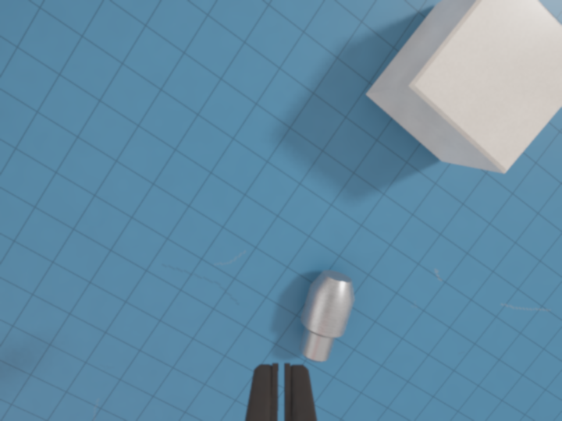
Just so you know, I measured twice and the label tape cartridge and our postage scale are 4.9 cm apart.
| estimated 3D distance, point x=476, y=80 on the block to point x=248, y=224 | 9.3 cm |
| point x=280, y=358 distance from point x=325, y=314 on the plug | 3.6 cm |
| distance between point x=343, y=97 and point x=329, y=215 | 4.6 cm |
